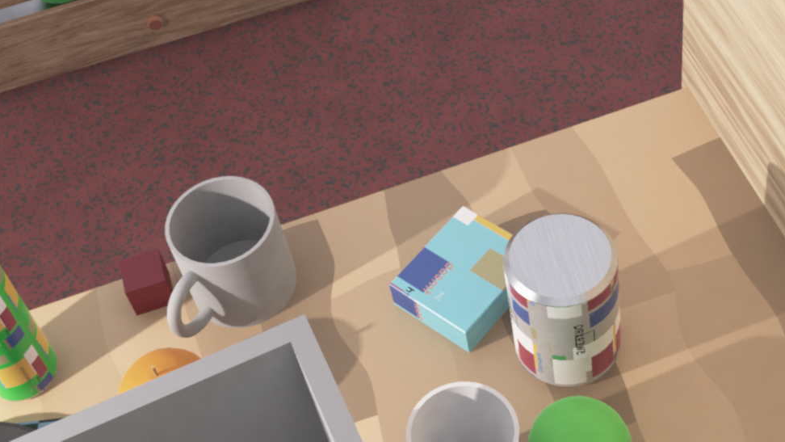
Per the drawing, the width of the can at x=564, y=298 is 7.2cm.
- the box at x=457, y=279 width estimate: 9.2cm
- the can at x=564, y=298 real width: 7.2cm
